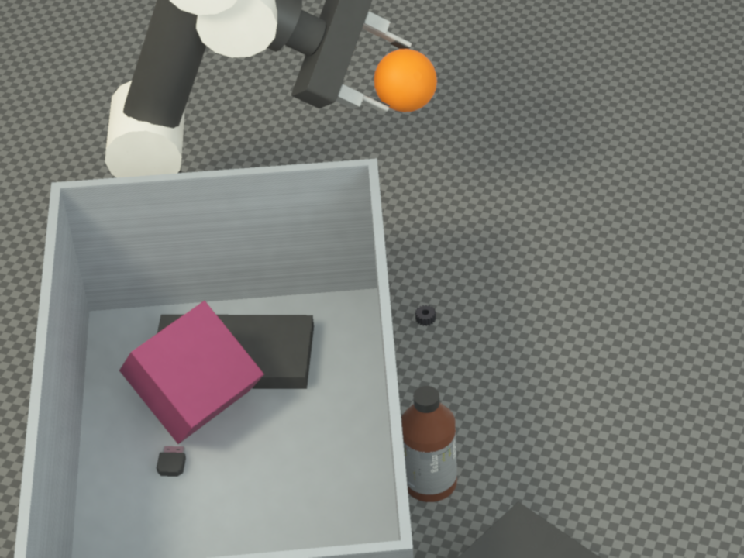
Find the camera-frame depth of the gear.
Around 2.34 meters.
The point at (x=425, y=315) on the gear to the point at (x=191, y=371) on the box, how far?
Close to 0.33 meters.
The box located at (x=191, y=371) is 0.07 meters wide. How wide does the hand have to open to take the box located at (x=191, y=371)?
No need to estimate: it's 0.07 meters.
